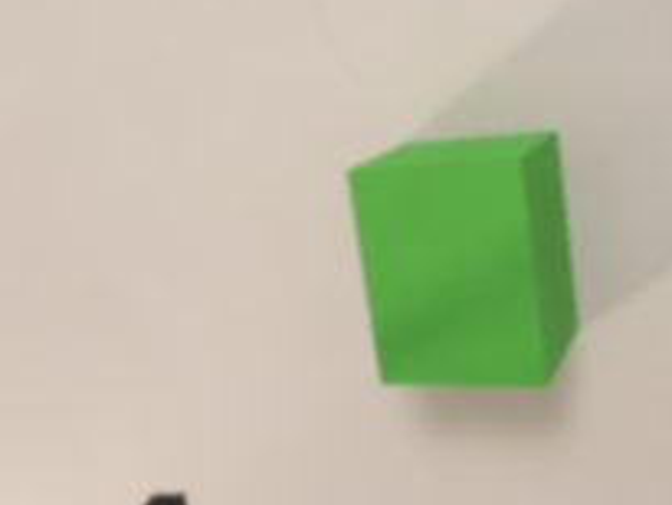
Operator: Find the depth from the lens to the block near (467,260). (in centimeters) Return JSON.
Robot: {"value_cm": 13.4}
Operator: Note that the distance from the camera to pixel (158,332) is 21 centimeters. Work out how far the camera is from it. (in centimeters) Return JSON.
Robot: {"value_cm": 21}
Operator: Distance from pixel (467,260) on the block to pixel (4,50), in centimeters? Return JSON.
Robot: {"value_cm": 11.8}
